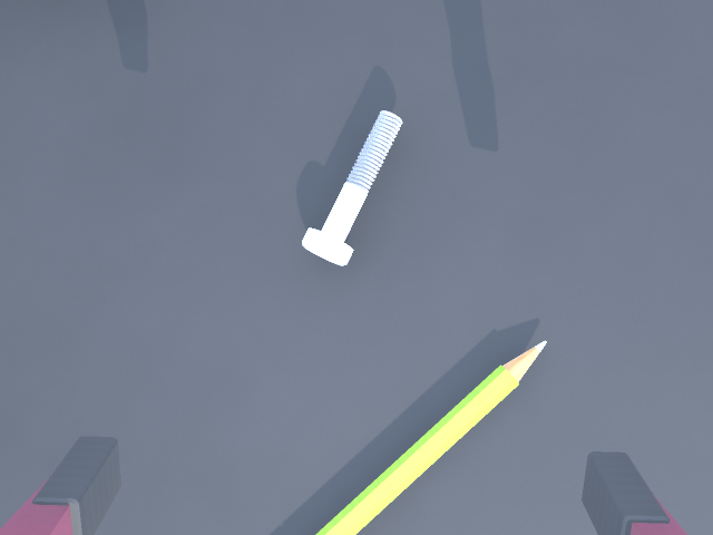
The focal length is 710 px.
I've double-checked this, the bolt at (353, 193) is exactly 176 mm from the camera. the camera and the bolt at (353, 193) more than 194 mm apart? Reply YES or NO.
NO.
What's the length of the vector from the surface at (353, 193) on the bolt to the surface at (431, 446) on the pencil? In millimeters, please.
63
